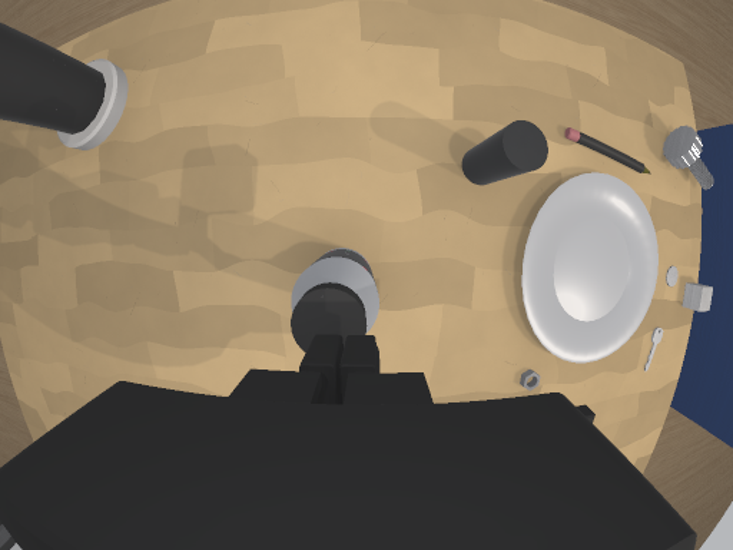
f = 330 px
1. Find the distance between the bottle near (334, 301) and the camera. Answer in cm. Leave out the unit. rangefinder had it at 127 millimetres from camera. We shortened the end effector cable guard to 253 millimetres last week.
12.7
